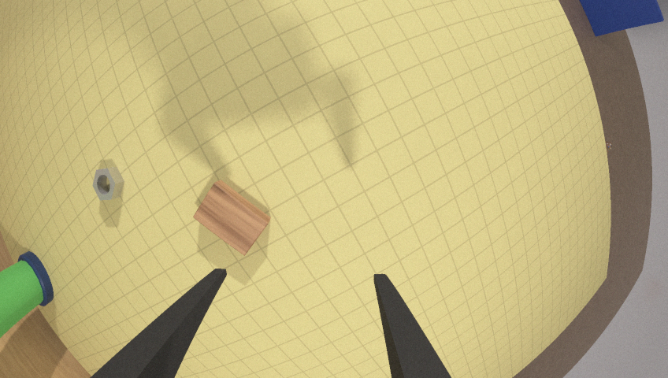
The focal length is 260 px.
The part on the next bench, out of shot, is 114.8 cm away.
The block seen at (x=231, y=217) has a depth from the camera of 21.2 cm.
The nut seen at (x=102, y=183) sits 20.1 cm from the camera.
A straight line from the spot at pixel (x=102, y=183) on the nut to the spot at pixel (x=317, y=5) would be 28.9 cm long.
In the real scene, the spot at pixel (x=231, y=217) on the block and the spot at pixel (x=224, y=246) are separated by 4.5 cm, point to point.
